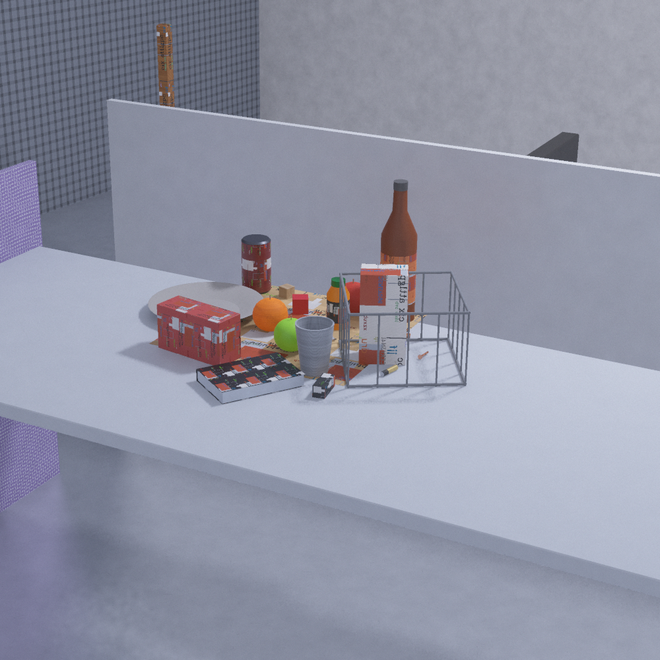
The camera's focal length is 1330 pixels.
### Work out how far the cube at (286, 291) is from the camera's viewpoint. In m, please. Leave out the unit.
2.94

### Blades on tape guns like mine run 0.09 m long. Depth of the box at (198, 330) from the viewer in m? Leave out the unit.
2.61

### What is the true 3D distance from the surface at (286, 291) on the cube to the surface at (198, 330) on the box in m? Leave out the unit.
0.38

